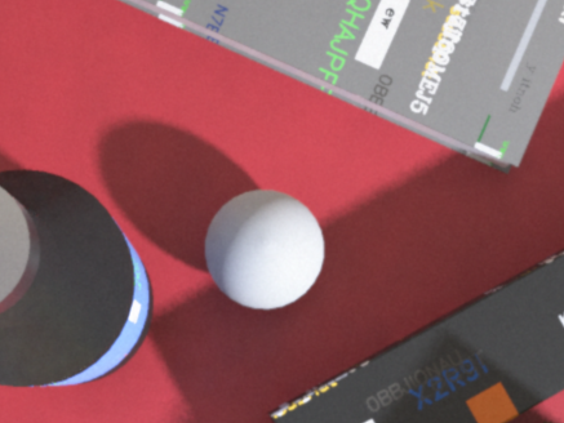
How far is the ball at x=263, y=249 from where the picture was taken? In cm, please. About 48 cm
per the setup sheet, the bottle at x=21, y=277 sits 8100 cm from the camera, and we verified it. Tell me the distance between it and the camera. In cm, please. About 28.8 cm, going by the photo. Is 8100 cm a typo?
